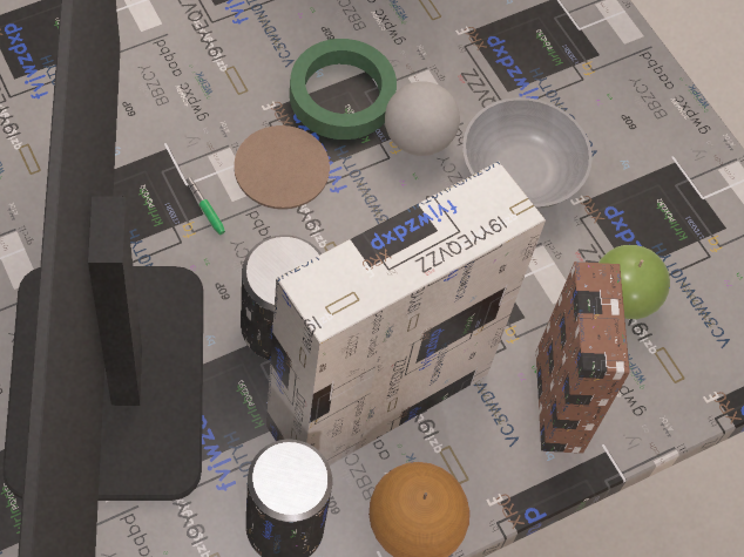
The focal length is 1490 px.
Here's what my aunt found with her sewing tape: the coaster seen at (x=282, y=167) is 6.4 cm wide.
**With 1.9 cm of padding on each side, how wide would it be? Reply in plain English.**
It works out to 10.2 cm.

